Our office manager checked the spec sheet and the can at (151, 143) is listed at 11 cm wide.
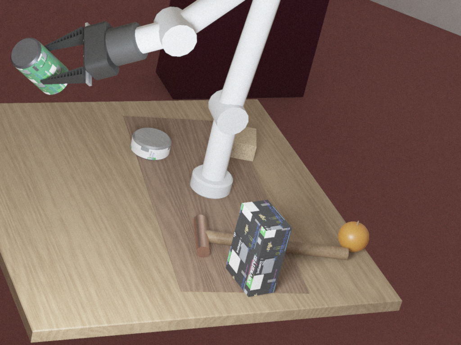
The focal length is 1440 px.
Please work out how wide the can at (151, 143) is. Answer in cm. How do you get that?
True size: about 11.0 cm (from the question)
So the width is 11.0 cm.
